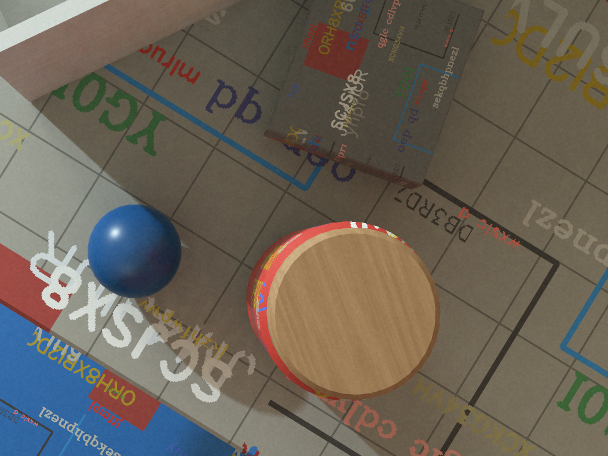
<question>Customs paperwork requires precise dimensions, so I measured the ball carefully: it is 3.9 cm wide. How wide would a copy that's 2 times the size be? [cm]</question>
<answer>7.8 cm</answer>
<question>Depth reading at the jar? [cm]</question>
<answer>around 42.2 cm</answer>
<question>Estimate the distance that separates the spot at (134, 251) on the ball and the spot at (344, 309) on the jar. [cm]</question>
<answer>around 12.3 cm</answer>
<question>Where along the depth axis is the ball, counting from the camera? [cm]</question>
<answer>around 51.8 cm</answer>
